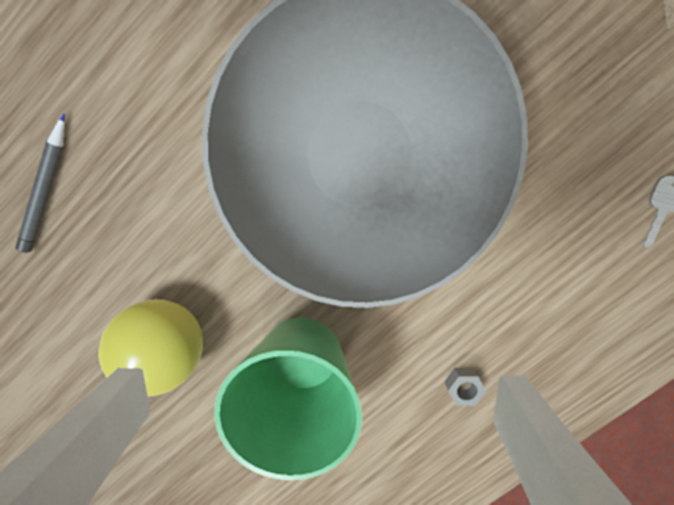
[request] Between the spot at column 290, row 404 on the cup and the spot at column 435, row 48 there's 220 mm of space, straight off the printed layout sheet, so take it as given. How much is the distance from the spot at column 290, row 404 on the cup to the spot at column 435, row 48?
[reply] The stated value is 220 mm.
